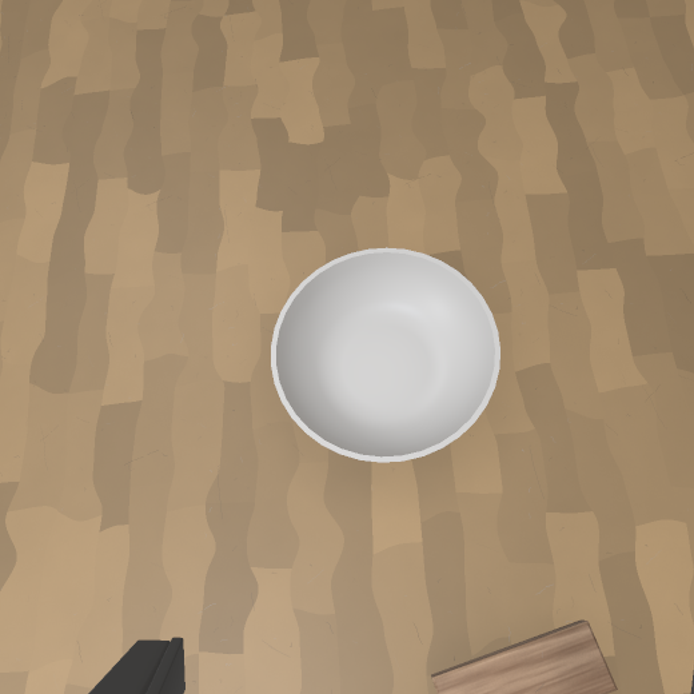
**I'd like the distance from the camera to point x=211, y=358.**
15.6 inches

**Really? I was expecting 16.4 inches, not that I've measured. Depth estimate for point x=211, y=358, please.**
15.6 inches

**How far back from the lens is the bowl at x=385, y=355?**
15.1 inches

